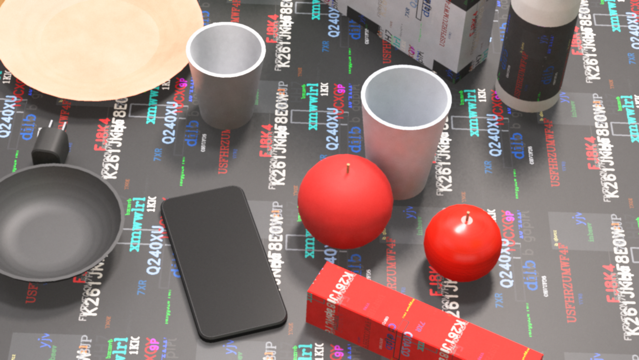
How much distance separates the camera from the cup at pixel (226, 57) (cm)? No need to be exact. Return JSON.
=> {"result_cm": 136}
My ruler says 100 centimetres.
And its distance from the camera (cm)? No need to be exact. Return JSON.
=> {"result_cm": 100}
